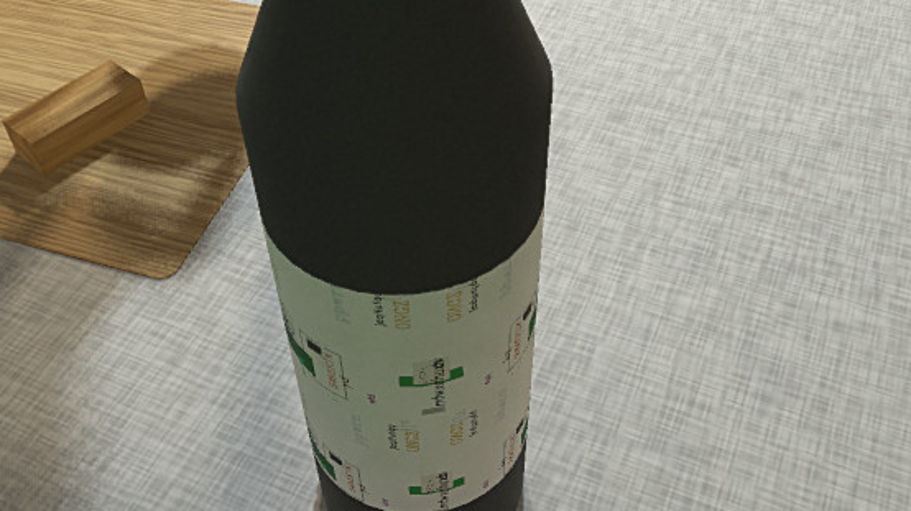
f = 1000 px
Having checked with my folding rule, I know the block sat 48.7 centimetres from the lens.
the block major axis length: 6.8 centimetres
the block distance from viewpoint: 48.7 centimetres
